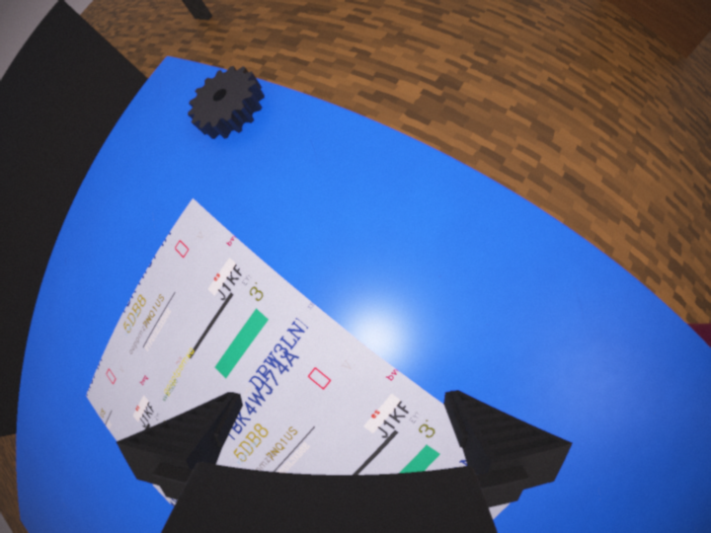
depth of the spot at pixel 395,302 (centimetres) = 17.7
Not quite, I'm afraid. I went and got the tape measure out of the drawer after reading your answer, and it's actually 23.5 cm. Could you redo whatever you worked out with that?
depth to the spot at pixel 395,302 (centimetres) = 23.5
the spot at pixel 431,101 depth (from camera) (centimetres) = 134.5
